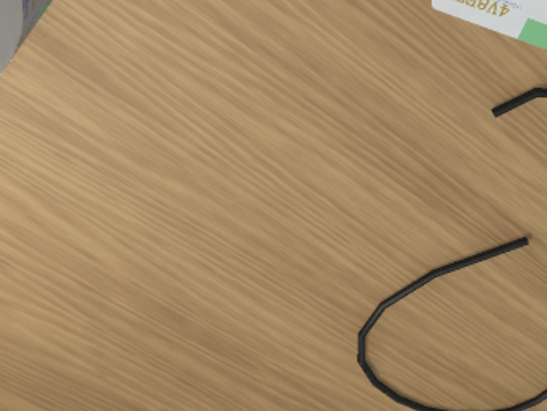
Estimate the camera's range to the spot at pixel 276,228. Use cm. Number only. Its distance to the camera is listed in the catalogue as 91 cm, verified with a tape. 91
